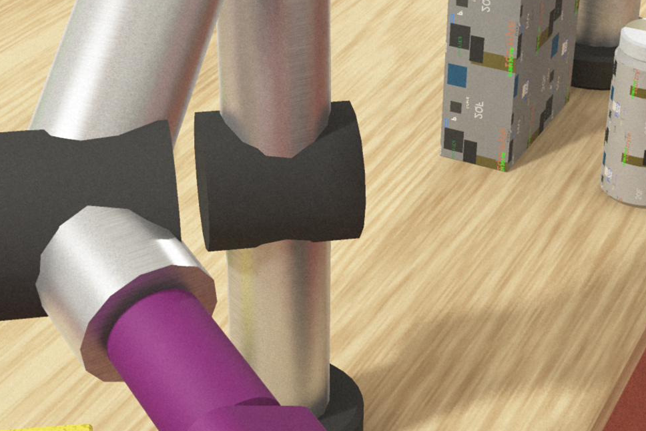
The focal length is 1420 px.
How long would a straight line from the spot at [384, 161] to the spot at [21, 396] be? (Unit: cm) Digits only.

42

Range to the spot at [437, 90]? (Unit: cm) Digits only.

136.4

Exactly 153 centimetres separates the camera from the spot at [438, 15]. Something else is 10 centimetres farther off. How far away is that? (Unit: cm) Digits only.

163

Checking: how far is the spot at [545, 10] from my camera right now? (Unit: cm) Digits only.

121.6

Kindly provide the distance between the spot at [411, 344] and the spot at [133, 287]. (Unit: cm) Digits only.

49

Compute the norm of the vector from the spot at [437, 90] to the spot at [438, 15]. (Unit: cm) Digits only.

18.4

